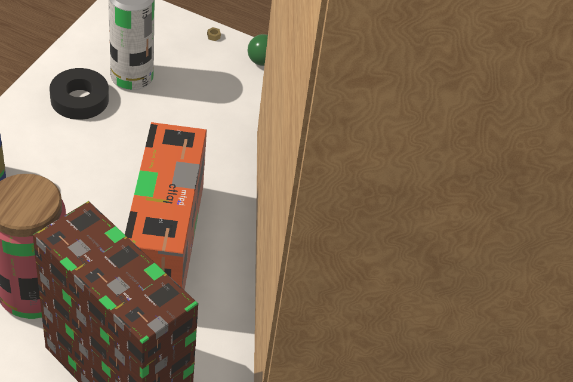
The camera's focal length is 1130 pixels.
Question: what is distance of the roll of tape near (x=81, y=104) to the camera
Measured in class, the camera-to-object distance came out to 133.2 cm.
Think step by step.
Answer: Distance = 133.2 cm (as stated)
There's nothing to calculate: the depth is 133.2 cm.
